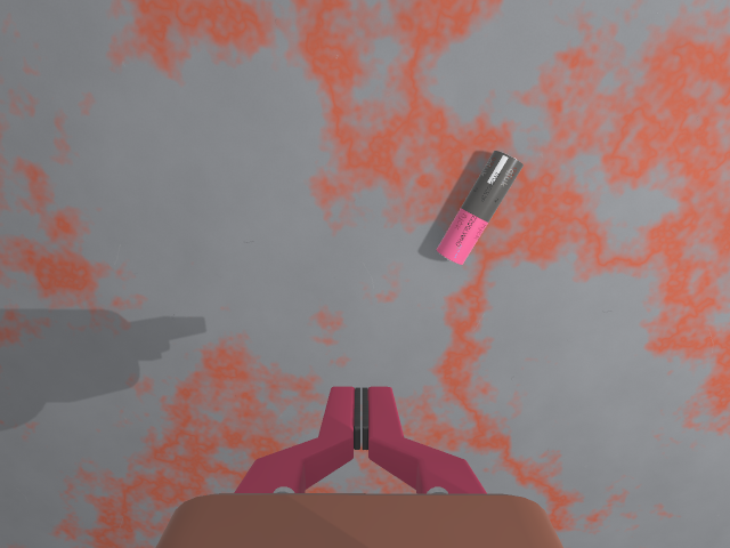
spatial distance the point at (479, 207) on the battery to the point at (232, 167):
14.5cm
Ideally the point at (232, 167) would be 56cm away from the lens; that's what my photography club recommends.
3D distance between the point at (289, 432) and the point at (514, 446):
17.2cm
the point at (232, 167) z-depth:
22.2cm
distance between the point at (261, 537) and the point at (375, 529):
2.1cm
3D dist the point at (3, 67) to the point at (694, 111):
38.3cm
